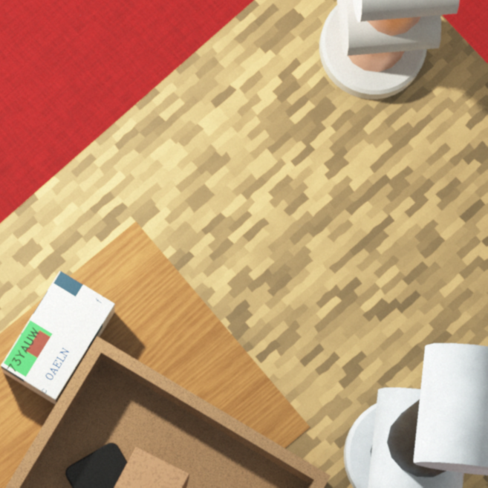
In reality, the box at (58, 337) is 0.07m wide.
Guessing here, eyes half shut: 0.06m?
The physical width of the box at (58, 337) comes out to 0.07m.
